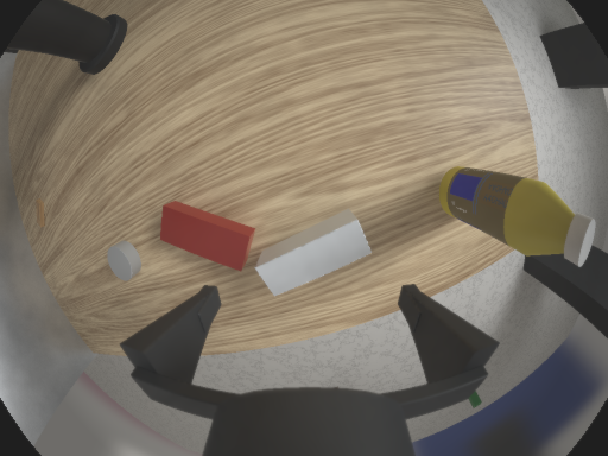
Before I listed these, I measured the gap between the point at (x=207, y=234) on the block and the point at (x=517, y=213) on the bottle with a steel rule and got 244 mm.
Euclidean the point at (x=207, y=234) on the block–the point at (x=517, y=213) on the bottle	244 mm
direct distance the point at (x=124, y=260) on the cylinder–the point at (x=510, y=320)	2253 mm
